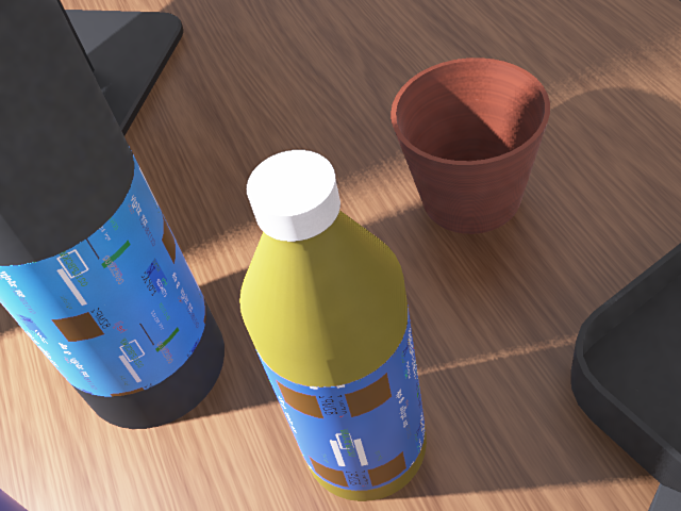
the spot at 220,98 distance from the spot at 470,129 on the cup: 8.3 in
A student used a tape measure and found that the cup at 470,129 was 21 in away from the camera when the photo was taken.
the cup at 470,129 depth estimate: 21 in
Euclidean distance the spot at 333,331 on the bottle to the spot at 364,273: 1 in
